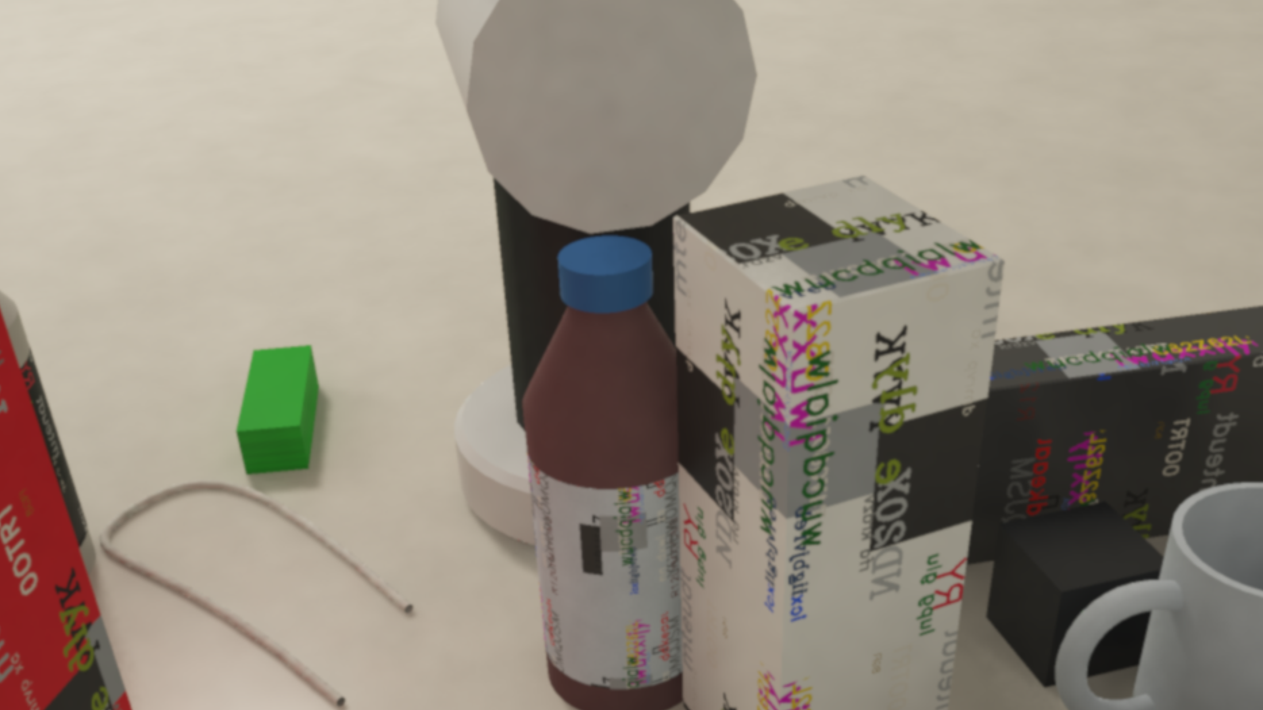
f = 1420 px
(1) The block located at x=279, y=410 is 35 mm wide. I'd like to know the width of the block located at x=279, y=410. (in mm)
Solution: 35 mm.
